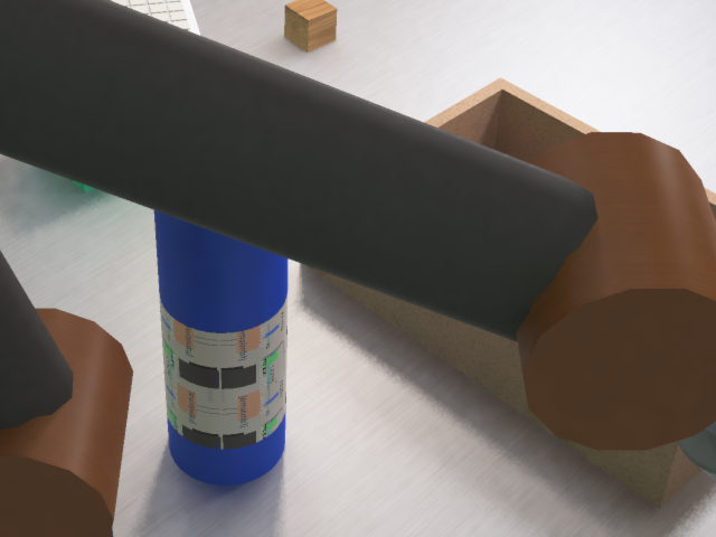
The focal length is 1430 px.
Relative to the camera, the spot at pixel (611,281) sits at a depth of 60.9 centimetres.
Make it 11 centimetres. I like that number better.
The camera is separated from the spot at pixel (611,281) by 60.9 centimetres.
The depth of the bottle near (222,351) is 95.7 centimetres.
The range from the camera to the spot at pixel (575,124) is 128.4 centimetres.
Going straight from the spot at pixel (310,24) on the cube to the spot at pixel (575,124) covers 33.2 centimetres.
